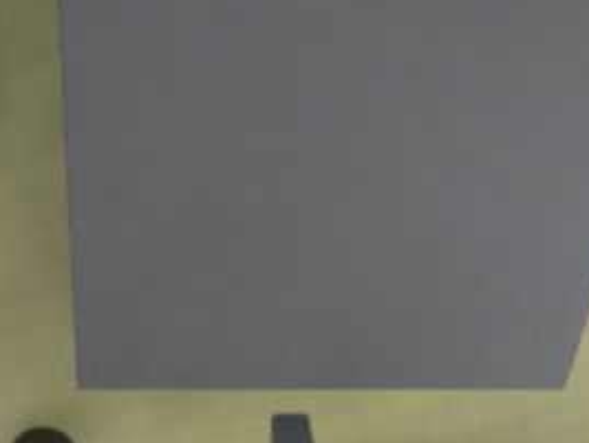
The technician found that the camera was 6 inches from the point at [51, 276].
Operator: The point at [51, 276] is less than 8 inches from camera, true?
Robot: Yes
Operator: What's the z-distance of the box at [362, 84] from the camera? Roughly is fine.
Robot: 5 inches
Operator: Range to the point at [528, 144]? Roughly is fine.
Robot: 5 inches
